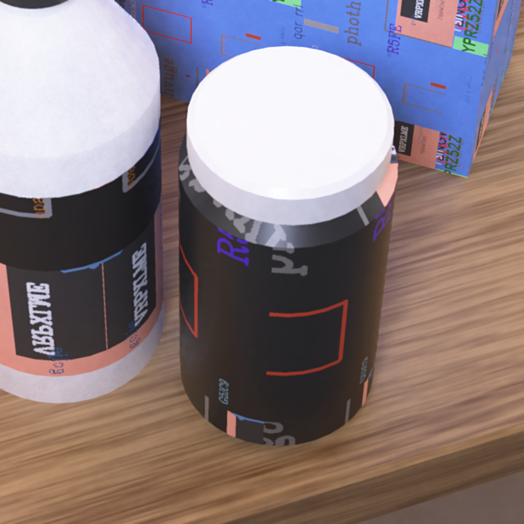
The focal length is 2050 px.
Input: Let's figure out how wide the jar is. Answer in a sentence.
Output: For the jar, the width is 2.4 inches.
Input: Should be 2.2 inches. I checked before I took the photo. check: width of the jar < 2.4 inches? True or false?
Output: True
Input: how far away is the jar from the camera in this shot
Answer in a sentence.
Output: The camera sees the jar at a depth of 20.3 inches.
